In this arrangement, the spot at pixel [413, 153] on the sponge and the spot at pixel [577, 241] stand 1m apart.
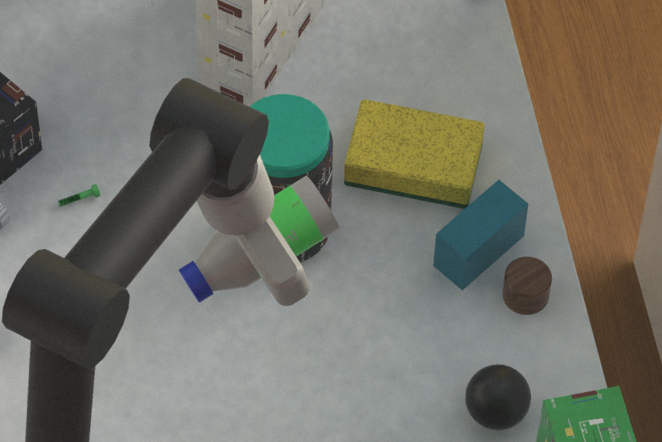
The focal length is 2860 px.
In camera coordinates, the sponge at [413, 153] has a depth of 2.5m.
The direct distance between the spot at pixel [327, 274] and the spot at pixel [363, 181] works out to 0.1m.
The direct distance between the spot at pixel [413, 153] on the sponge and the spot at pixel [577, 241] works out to 1m.
